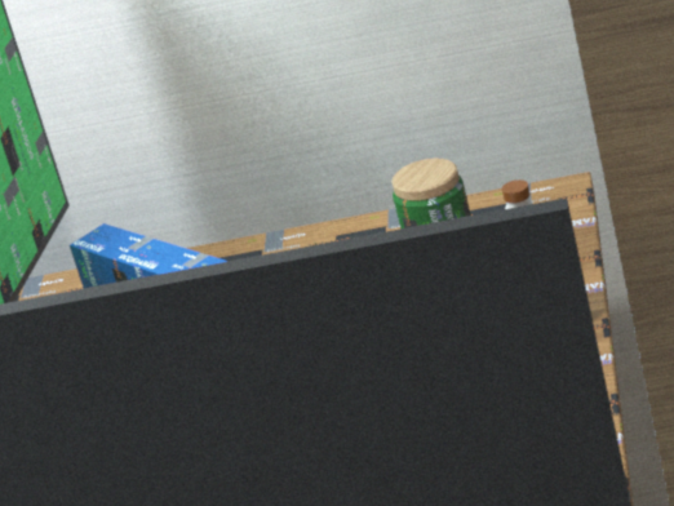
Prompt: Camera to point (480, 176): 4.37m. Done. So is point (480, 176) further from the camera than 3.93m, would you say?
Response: Yes.

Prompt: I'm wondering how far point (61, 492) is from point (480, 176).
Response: The straight-line distance between point (480, 176) and point (61, 492) is 1.61m.

